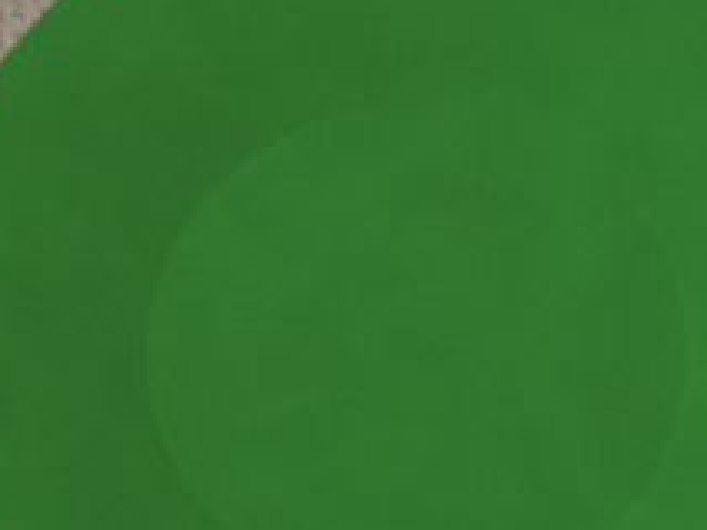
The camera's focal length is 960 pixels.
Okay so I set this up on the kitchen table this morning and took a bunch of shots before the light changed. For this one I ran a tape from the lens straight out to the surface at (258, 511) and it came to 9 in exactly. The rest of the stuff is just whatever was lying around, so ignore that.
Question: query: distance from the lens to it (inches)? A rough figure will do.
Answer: 9 in

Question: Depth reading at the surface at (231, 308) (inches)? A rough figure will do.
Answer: 8 in

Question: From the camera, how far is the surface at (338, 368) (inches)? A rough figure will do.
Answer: 9 in

